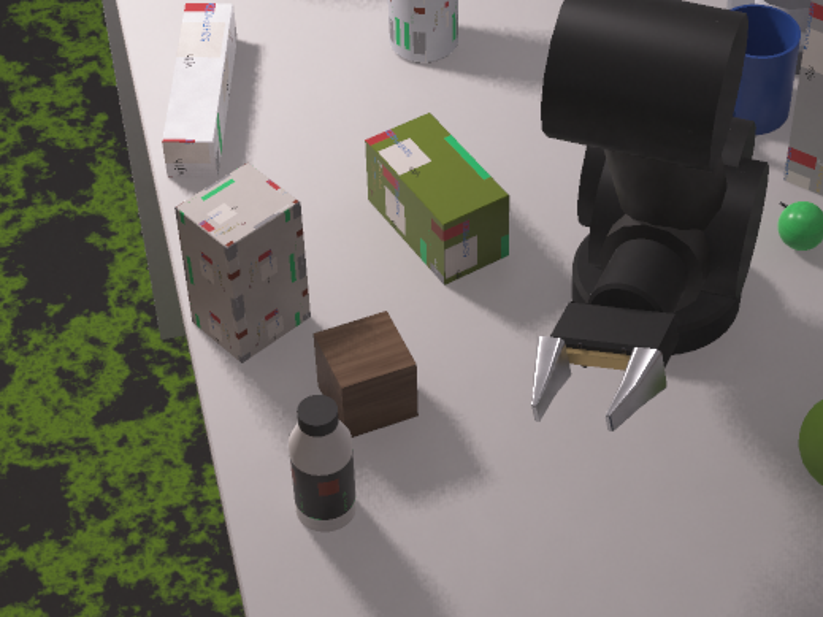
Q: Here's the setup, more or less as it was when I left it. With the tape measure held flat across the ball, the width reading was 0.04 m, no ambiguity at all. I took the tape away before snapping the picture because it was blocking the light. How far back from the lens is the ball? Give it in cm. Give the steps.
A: Real size ≈ 4.0 cm (as stated)
Endpoints: (785, 243), (818, 209)
Size in pixels = √((818 - 785)² + (243 - 209)²) = 47 px
Focal length ≈ 2030 px
Distance = focal length · real size / size in pixels = 2030 · 4.0 / 47 = 172.8 cm
